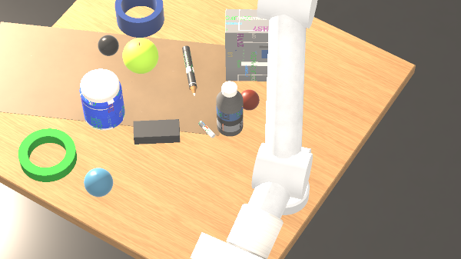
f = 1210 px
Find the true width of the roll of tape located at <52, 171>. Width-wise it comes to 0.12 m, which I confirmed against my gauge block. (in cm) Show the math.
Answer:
Real size = 12.0 cm (as stated)
So the width is 12.0 cm.
